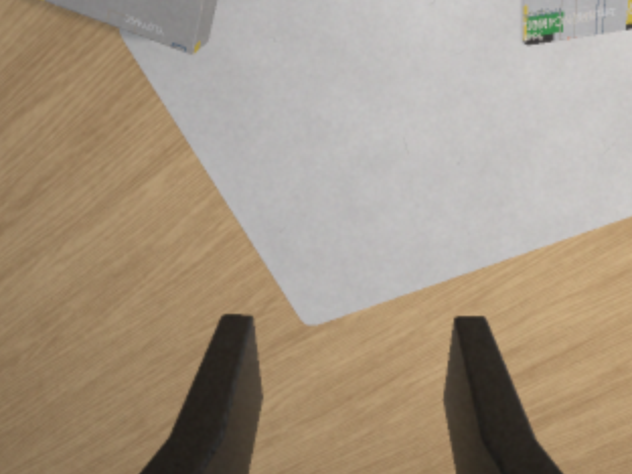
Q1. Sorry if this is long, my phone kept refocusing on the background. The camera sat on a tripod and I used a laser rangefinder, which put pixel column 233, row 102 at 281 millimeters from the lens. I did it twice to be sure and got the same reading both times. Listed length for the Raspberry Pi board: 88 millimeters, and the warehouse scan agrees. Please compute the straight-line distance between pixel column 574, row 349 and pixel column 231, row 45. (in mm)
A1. 283 millimeters

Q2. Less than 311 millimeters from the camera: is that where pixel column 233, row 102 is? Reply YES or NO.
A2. YES

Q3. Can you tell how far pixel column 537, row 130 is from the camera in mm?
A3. 276 millimeters

